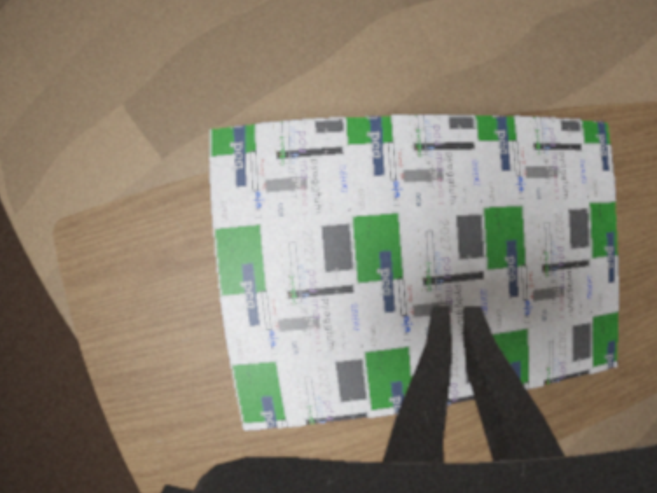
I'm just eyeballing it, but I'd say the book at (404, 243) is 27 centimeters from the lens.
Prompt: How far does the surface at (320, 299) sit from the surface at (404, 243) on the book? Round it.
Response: 5 centimeters

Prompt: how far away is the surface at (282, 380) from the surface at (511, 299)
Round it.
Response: 13 centimeters

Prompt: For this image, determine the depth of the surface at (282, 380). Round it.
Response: 21 centimeters

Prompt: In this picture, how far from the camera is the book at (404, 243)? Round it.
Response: 21 centimeters

